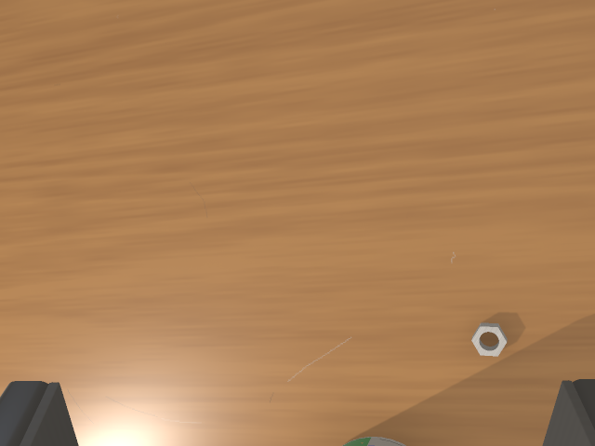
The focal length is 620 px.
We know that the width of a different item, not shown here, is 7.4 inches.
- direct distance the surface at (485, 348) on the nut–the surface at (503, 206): 3.1 inches
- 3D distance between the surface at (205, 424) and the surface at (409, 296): 6.3 inches
